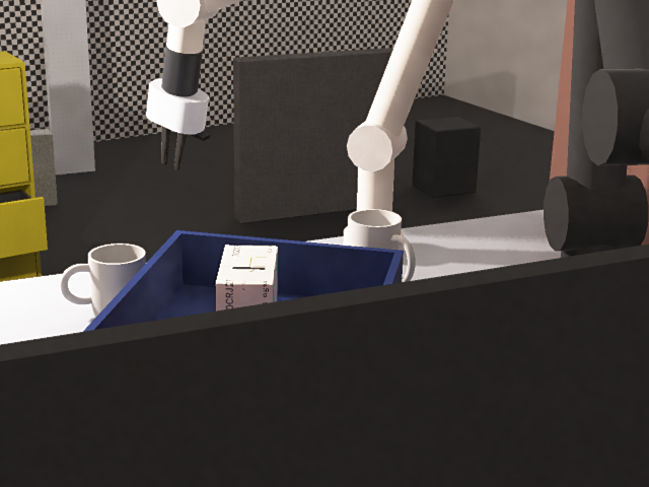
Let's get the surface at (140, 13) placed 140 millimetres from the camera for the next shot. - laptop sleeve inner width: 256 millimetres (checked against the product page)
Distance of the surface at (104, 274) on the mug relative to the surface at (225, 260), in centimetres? 14.7
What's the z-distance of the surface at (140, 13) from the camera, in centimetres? 469.9
